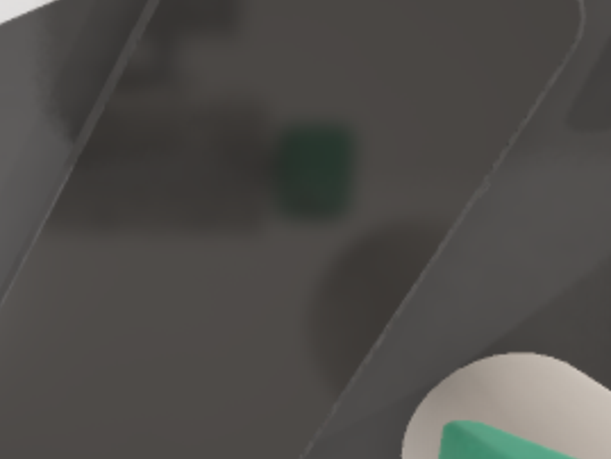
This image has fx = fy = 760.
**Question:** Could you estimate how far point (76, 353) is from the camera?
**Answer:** About 157 mm.

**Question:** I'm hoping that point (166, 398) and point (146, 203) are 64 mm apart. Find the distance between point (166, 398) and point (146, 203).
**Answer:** About 44 mm, straight-line.

